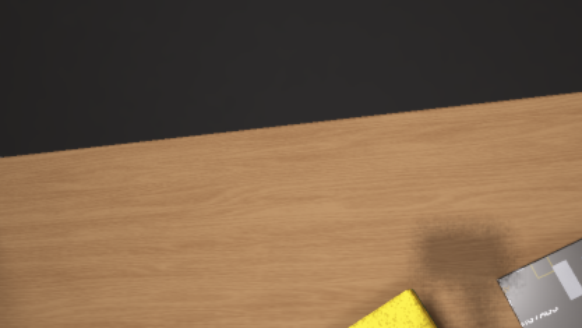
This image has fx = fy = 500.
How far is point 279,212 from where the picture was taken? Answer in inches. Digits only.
17.9
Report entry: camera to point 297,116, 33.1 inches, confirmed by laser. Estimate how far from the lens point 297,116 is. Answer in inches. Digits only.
33.1
